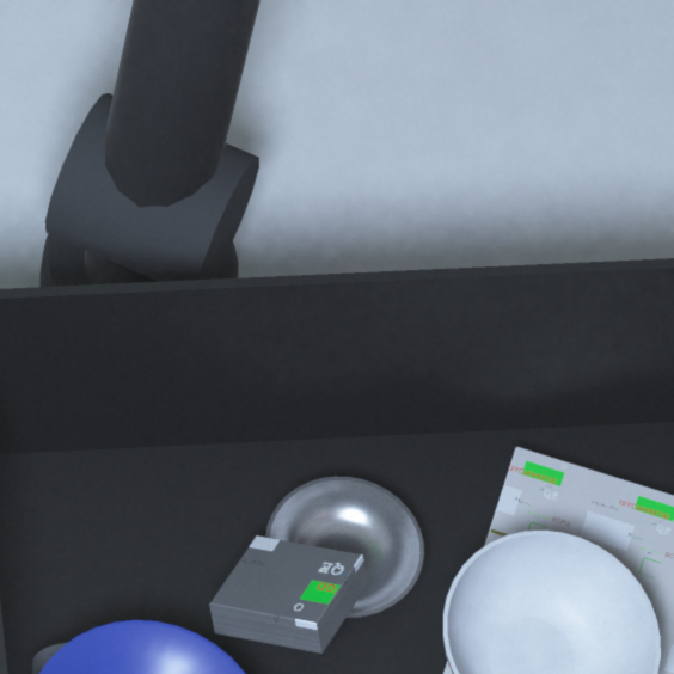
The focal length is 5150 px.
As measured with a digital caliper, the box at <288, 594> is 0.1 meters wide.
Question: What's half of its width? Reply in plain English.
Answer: Going by the figure you gave, it's 0.05 meters.

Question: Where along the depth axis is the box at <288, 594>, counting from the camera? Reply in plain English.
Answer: That's 3.97 meters.

